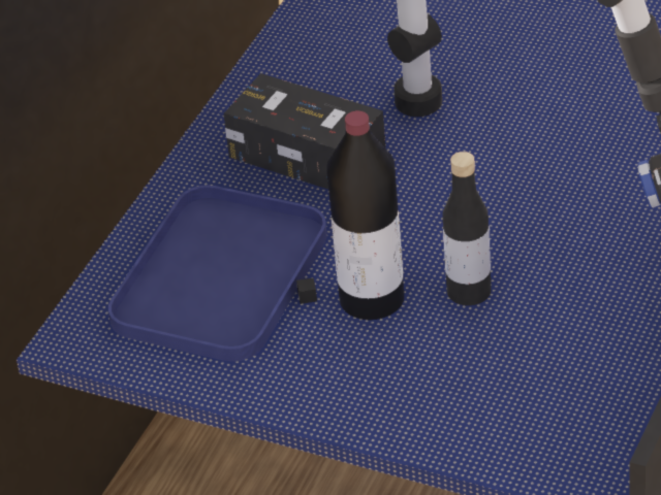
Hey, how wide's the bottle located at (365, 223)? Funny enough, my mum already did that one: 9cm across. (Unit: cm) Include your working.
Actual size ≈ 9.0 cm (given)
Answer: 9.0 cm
